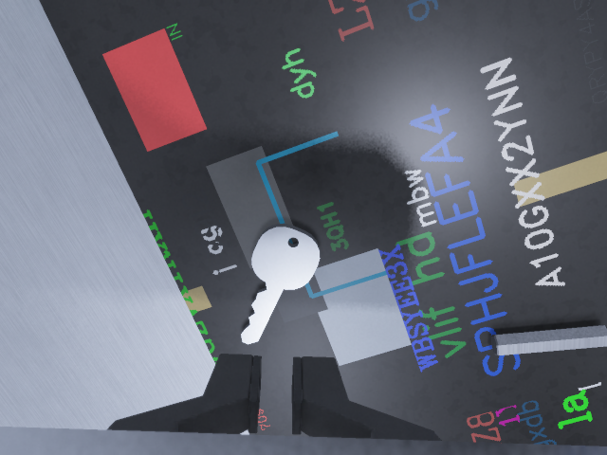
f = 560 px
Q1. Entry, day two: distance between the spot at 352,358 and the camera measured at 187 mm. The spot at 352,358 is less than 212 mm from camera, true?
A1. Yes.

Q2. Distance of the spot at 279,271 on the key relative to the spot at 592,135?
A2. 99 mm.

